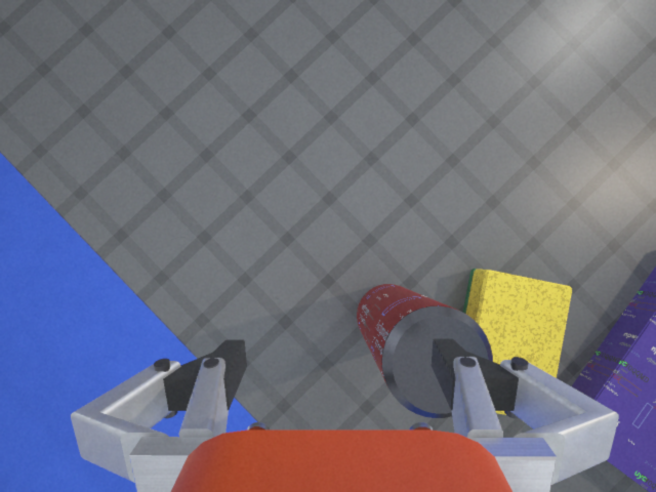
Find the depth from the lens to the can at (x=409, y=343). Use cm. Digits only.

16.1

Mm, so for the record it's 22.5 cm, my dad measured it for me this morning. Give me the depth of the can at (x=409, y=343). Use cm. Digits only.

22.5

